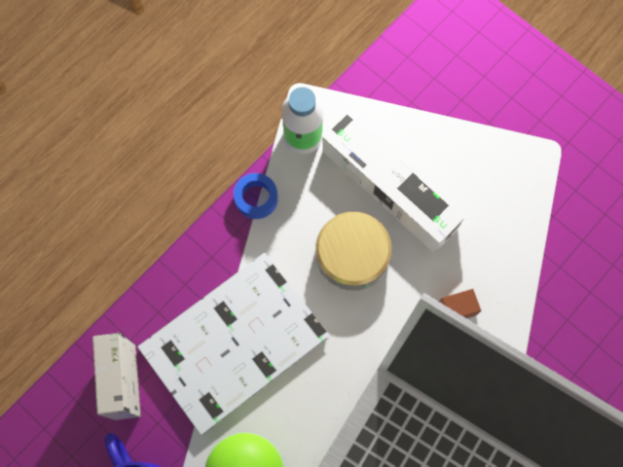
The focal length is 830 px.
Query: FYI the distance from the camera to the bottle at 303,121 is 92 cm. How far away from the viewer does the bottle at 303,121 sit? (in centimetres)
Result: 92 centimetres.
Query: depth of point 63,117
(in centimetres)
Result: 196.4 centimetres.
